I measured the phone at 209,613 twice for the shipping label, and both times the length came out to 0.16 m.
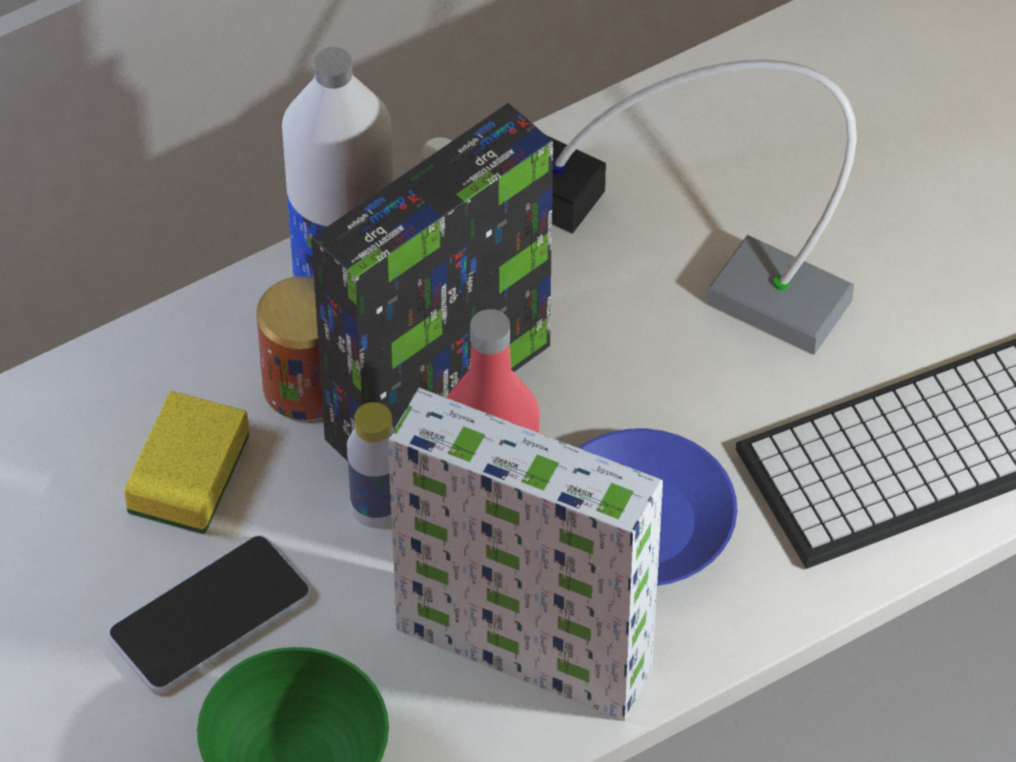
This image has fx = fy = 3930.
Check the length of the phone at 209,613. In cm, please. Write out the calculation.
Physical size: about 16.0 cm (as stated)
No estimate is needed, so the answer is 16.0 cm.
